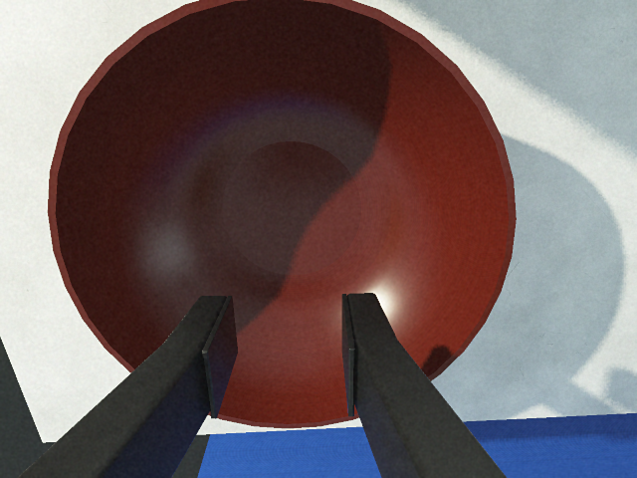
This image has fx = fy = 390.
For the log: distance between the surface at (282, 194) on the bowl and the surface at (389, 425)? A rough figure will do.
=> That's roughly 6 inches.
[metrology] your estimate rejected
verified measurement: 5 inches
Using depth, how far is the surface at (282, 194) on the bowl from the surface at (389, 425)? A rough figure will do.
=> Based on your figure, 5 inches.
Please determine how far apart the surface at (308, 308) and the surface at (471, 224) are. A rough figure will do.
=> I get 3 inches.
